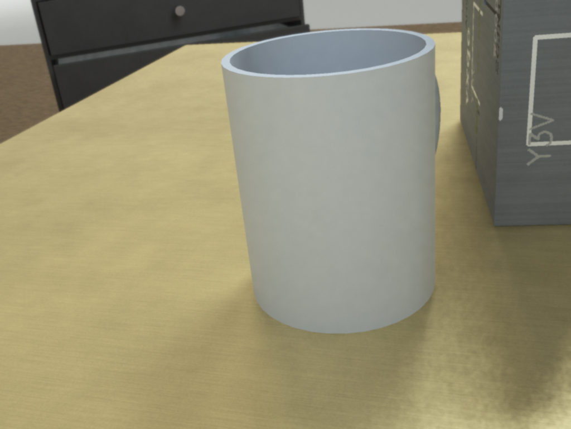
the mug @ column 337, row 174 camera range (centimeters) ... 21
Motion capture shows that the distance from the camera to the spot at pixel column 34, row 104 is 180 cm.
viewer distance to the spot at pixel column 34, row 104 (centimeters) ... 180
